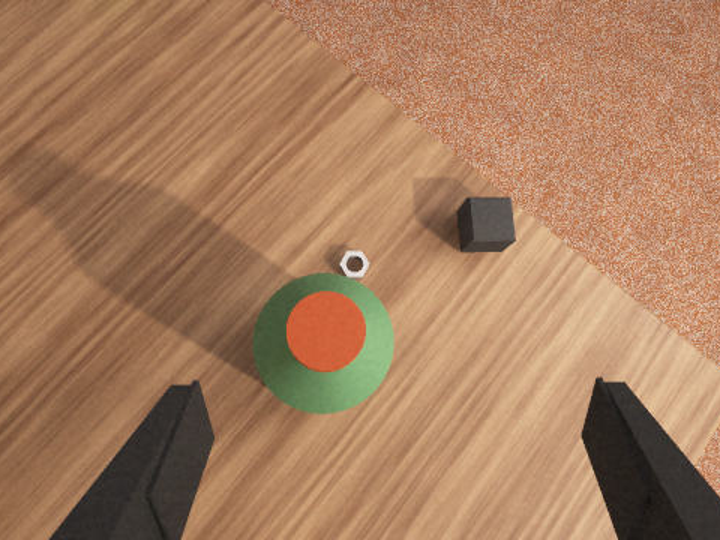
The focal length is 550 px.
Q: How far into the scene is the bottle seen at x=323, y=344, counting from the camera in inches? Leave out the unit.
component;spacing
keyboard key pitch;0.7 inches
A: 8.2
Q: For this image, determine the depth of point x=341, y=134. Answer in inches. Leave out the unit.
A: 14.6
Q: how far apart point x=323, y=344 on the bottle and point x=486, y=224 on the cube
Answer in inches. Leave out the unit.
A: 6.5
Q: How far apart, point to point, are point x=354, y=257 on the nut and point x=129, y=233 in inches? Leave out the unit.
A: 5.4
